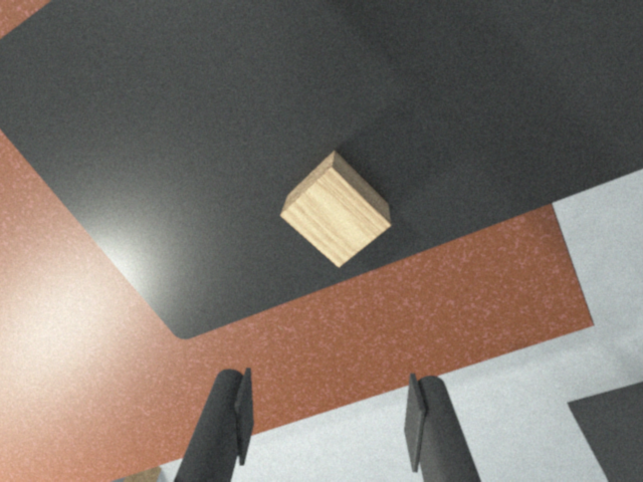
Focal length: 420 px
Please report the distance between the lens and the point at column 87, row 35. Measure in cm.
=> 32.2 cm
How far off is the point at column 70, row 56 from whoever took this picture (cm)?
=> 33 cm
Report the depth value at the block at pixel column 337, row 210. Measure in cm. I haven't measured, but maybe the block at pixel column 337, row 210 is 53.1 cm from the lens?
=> 33 cm
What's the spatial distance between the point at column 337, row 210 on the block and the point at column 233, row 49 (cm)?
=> 14.7 cm
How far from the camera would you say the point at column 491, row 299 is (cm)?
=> 41.4 cm
